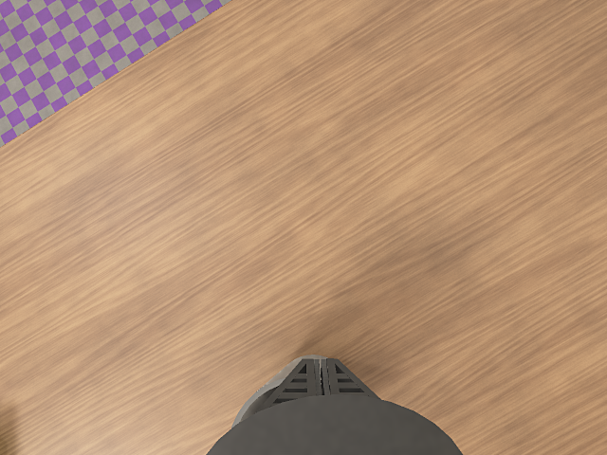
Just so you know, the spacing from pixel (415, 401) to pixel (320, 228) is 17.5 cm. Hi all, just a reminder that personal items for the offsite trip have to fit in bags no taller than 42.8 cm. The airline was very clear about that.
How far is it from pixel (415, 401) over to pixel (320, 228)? 17.5 cm.
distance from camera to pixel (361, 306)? Approx. 36.4 cm.
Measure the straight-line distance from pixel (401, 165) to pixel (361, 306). Approx. 13.4 cm.
